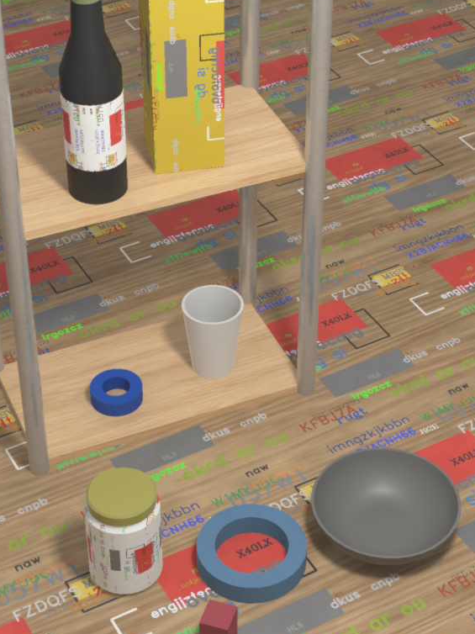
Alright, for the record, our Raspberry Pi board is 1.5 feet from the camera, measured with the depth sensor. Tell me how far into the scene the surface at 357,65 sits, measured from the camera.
7.7 feet.

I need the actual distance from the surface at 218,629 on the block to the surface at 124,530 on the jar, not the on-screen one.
0.4 feet.

